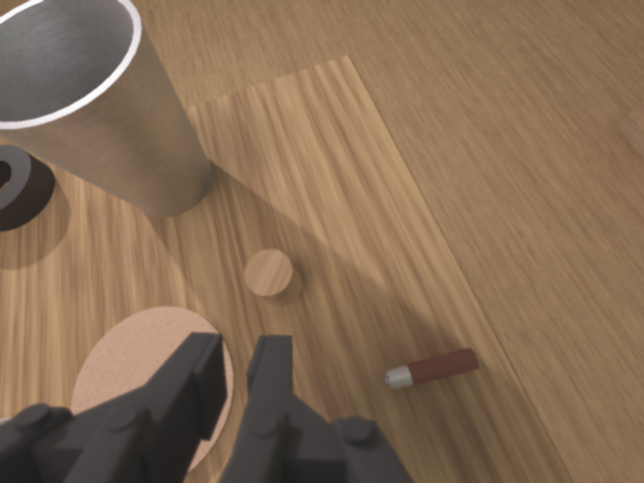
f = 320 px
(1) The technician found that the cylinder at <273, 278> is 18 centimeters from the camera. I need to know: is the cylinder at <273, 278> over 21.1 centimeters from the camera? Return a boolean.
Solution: False
